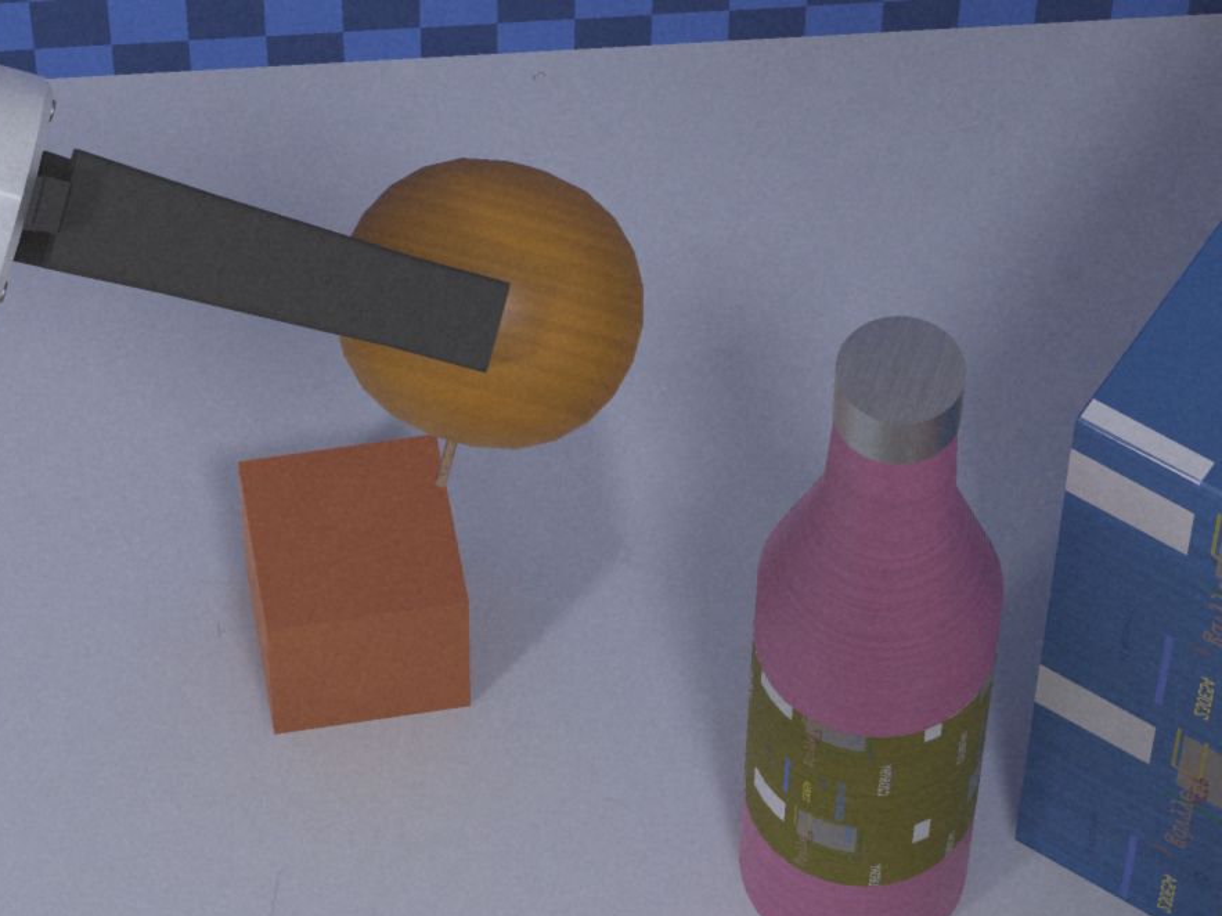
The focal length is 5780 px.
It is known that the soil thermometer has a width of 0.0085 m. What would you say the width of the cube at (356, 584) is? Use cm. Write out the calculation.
Depth ≈ 150.9 cm
Opposite edges: (250, 598), (461, 568)
Size in pixels = √((461 − 250)² + (598 − 568)²) = 213 px
True size = depth × size in pixels ÷ focal length = 150.9 × 213 ÷ 5780 = 5.6 cm
